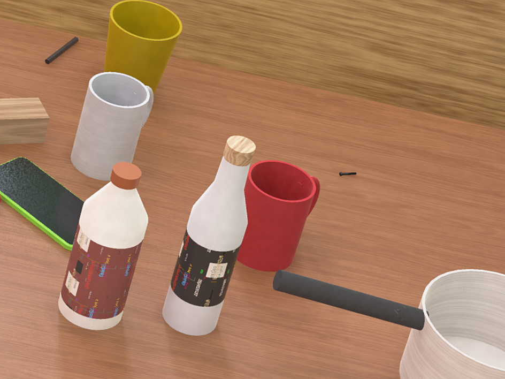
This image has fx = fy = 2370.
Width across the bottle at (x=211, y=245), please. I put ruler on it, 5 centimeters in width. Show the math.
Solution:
Actual size ≈ 5.0 cm, as given
Answer: 5.0 cm
